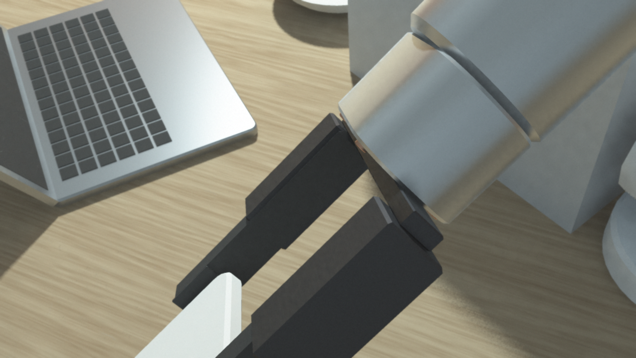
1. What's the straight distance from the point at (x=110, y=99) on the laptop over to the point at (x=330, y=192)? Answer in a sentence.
That's roughly 0.525 m.
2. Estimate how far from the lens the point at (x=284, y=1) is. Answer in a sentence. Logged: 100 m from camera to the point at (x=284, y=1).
100 m can't be right. It looks like about 0.867 m.
